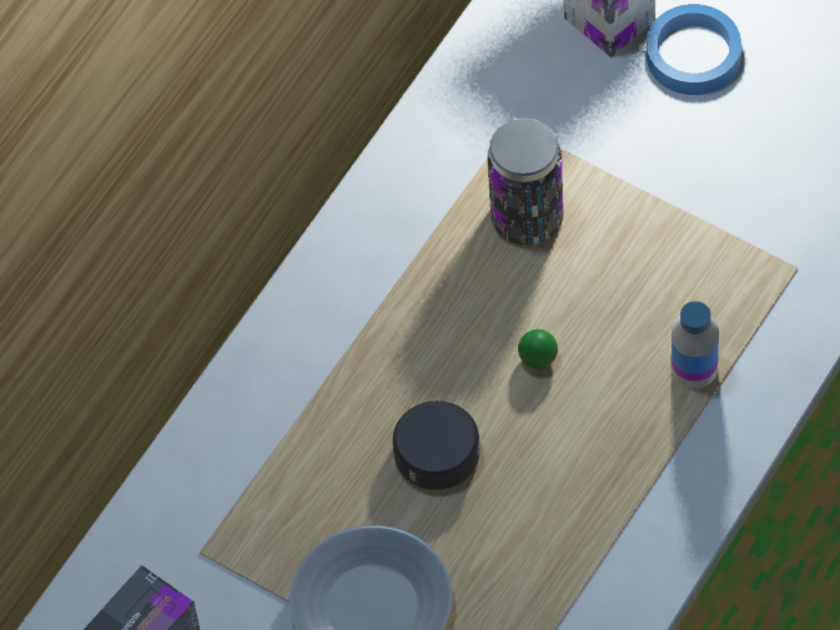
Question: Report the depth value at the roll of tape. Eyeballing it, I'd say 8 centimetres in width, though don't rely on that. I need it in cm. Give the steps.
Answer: Actual span ≈ 9.7 cm
Edges: (647, 49), (740, 49)
Apparent span = 740 − 647 = 93 px
Focal length ≈ 4040 px
Distance from the camera = focal length × actual span / apparent span = 4040 × 9.7 / 93 = 421.4 cm
